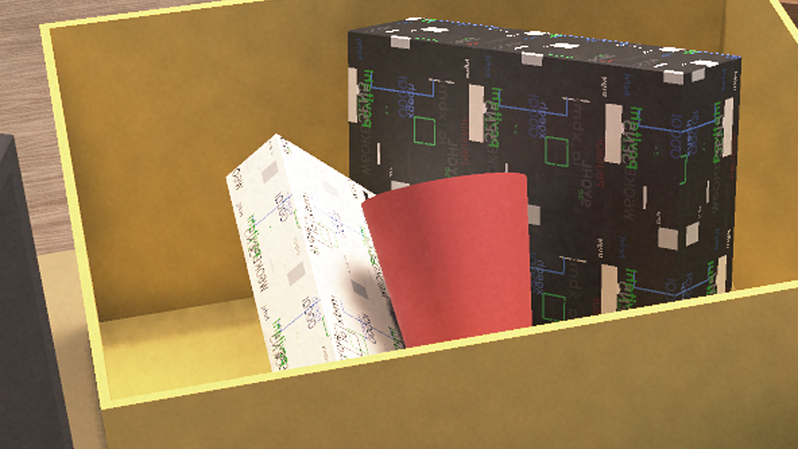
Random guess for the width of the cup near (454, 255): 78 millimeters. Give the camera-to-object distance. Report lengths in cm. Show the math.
Real size ≈ 7.1 cm
Opposite edges: (382, 271), (528, 245)
Apparent size = √((528 - 382)² + (271 - 245)²) = 148 px
Focal length ≈ 1960 px
Depth = focal length × real size / apparent size = 1960 × 7.1 / 148 = 94.0 cm
